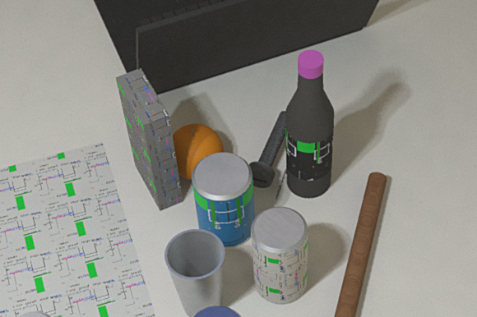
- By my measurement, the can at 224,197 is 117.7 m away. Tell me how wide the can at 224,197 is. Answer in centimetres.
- 7.2 cm
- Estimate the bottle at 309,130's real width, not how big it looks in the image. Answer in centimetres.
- 5.8 cm
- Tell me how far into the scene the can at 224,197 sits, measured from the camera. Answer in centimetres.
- That 117.7 m doesn't fit this picture. I'd estimate 117.7 cm.
